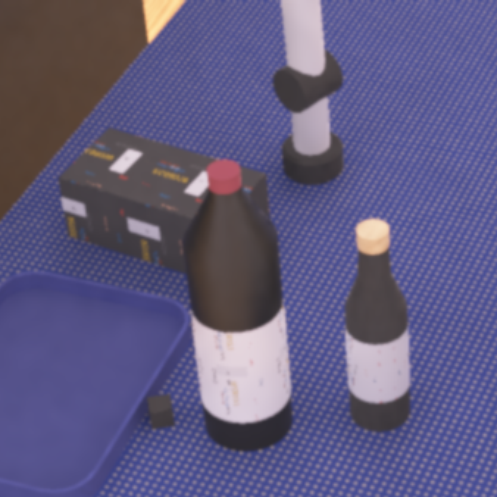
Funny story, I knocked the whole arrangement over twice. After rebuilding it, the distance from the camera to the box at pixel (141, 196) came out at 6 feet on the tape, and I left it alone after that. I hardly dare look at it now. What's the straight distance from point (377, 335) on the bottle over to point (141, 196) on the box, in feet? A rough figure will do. About 1 foot
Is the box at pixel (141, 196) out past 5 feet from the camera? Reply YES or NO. YES
